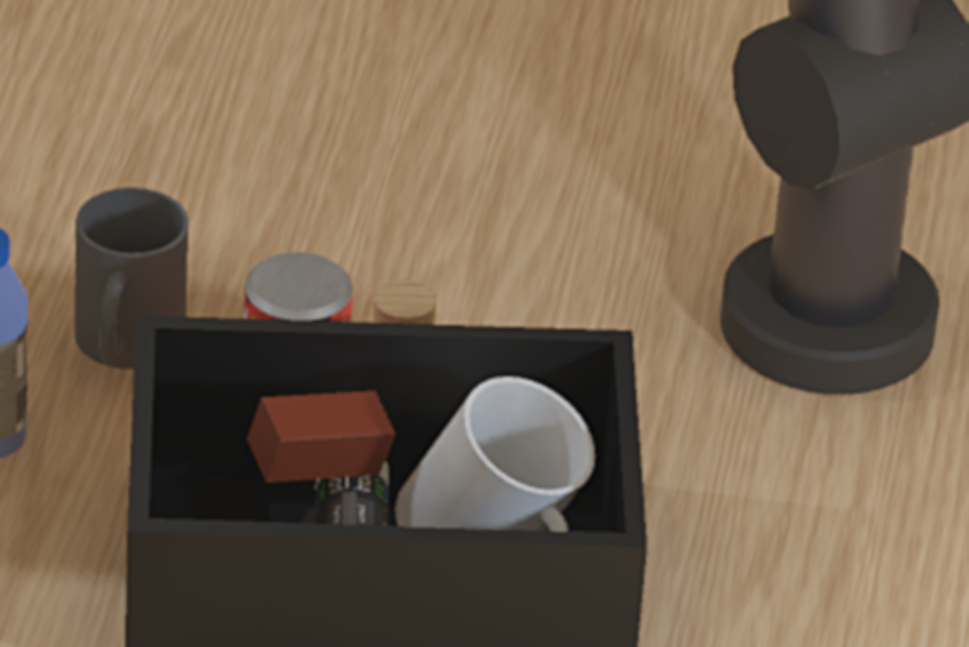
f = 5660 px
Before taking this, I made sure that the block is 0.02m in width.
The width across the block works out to 0.02m.
